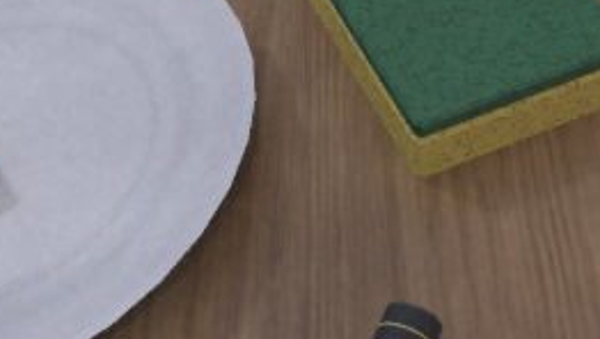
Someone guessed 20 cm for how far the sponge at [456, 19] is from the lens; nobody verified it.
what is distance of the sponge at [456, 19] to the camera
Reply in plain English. It's about 21 cm away.
